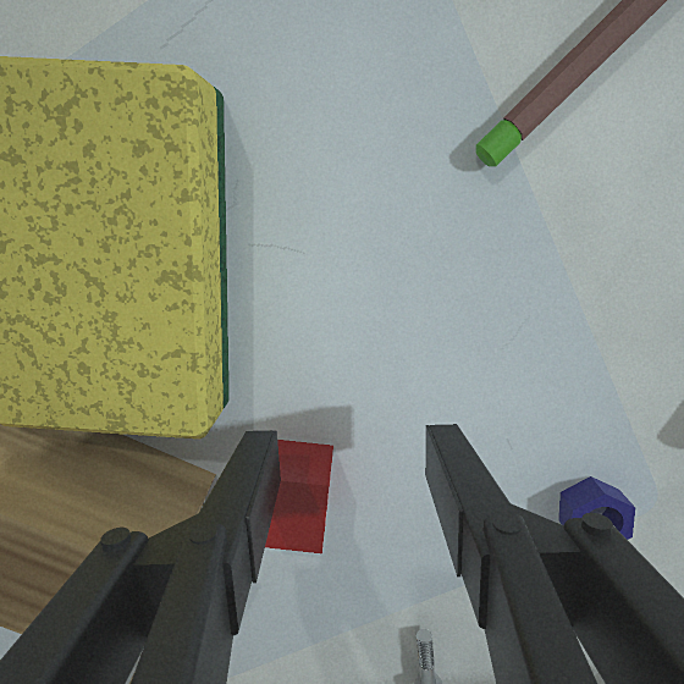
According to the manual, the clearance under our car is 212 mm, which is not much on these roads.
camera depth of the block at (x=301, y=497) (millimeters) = 136
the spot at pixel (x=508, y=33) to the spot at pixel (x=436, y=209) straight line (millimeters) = 47
